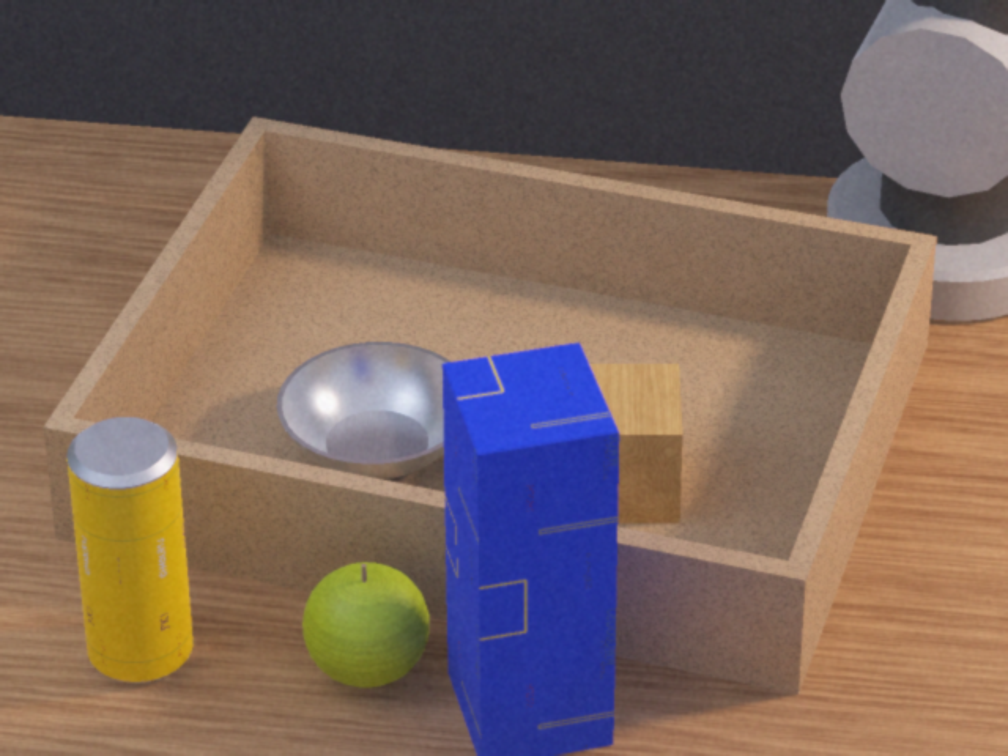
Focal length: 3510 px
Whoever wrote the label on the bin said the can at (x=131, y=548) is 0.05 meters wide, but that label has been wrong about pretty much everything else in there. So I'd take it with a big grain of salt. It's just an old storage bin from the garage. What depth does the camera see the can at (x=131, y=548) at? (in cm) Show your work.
Real size ≈ 5.2 cm
Edge pixels: (78, 554), (185, 546)
Size in the image = √((185 - 78)² + (554 - 546)²) = 107 px
Distance from the camera = focal length × real size / size in the image = 3510 × 5.2 / 107 = 170.6 cm
